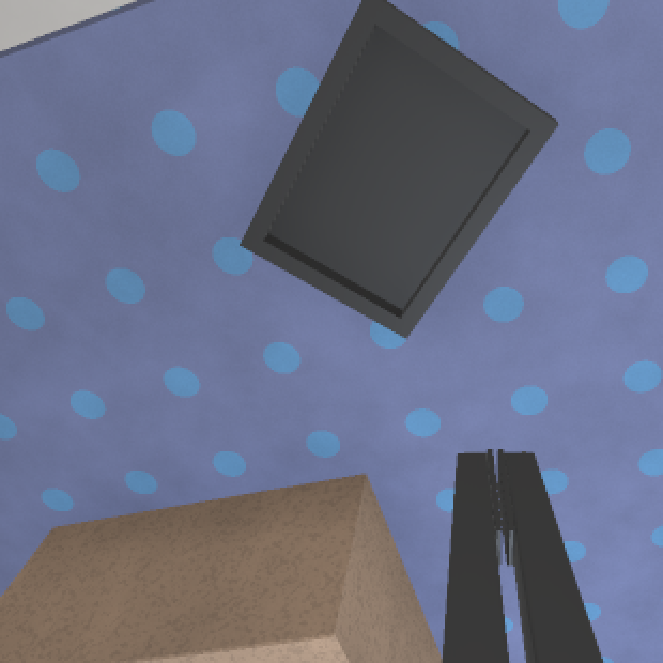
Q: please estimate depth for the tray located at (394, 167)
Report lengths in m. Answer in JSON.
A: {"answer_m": 0.224}
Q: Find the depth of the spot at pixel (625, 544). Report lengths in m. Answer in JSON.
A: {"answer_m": 0.294}
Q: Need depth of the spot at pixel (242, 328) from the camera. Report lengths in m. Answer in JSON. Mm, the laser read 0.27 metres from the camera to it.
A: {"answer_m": 0.27}
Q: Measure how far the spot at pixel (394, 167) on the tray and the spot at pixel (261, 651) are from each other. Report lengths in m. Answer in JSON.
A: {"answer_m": 0.182}
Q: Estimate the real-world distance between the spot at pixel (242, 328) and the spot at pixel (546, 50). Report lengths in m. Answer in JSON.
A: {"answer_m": 0.157}
